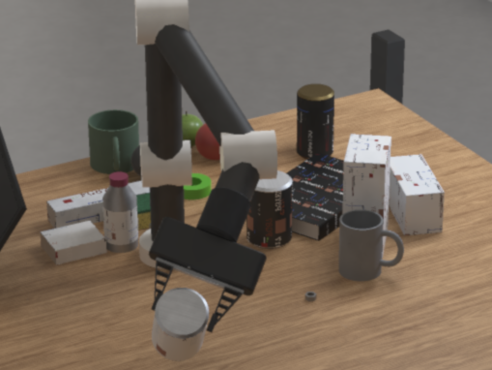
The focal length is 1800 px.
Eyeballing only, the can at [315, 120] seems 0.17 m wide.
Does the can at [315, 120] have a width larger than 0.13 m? no
